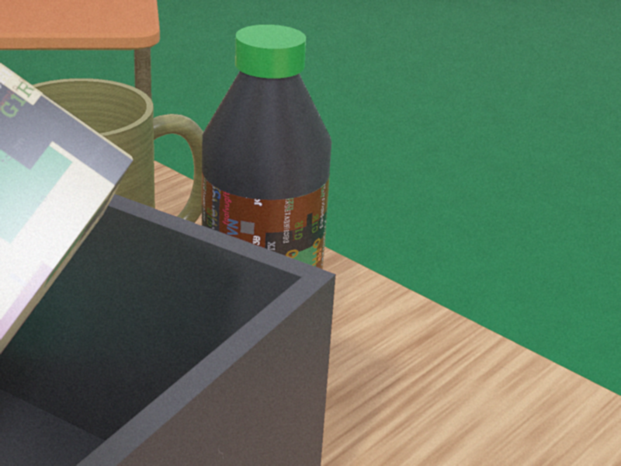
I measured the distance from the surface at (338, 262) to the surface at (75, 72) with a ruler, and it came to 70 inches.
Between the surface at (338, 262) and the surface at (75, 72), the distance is 70 inches.
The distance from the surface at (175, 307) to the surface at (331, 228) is 53 inches.
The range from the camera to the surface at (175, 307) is 12 inches.
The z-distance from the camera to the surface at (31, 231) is 8 inches.
